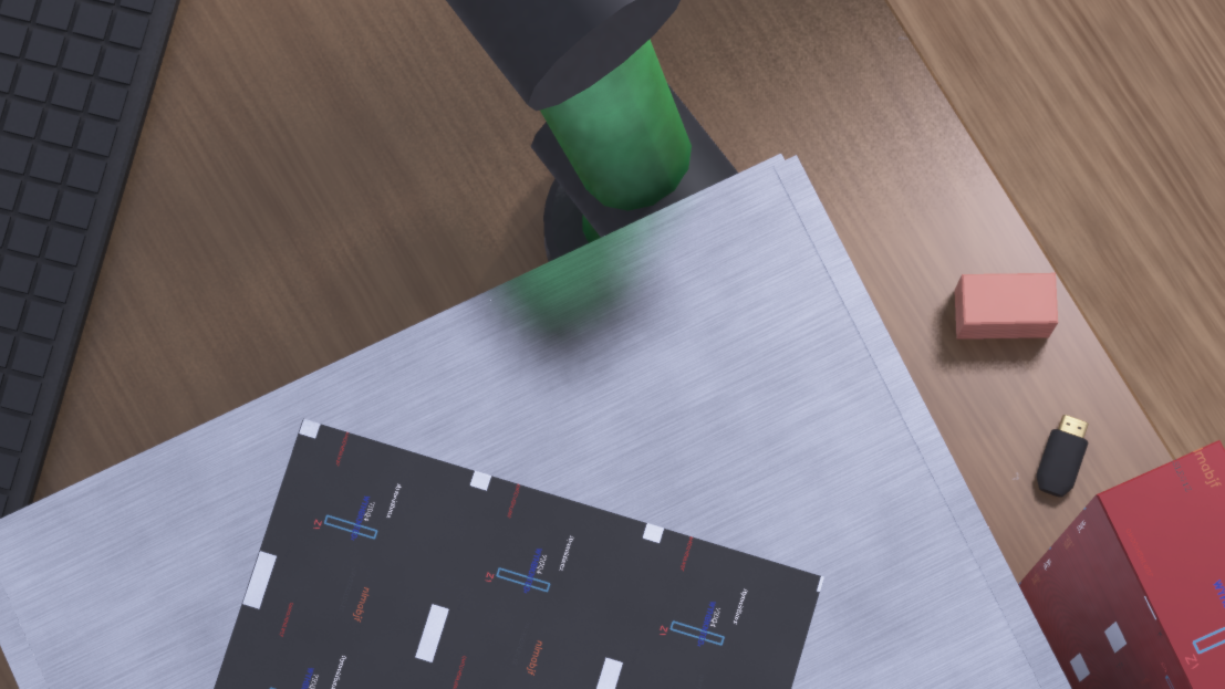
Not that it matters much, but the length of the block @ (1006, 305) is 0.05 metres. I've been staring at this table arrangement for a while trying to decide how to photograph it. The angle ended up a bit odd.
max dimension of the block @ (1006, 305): 0.05 metres
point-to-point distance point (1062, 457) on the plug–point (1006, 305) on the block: 0.08 metres
